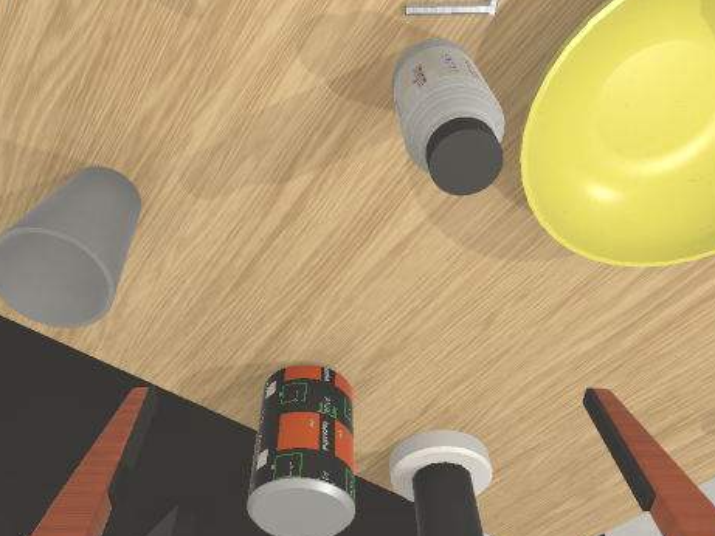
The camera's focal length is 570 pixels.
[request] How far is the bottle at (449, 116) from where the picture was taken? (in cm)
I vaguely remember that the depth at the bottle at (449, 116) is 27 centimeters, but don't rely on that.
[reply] Approximately 24 centimeters.
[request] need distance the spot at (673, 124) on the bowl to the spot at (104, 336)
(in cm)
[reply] Approximately 41 centimeters.
